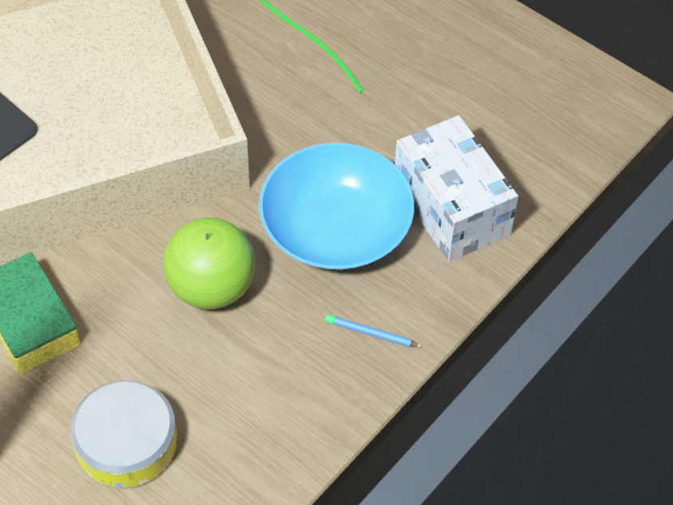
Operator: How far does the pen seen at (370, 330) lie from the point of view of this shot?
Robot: Relative to the camera, the pen seen at (370, 330) sits at a depth of 1.3 meters.
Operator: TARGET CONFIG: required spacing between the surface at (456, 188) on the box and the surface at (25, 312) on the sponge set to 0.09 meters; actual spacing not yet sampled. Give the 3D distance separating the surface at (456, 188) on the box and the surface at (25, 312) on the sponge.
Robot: As the crow flies, the surface at (456, 188) on the box to the surface at (25, 312) on the sponge is 0.39 meters.
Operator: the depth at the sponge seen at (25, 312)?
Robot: The range from the camera to the sponge seen at (25, 312) is 1.28 meters.
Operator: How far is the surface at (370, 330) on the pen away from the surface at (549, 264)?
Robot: In the real scene, the surface at (370, 330) on the pen and the surface at (549, 264) are separated by 0.93 meters, point to point.
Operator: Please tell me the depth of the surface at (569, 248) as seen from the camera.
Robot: The distance from the camera to the surface at (569, 248) is 2.21 meters.
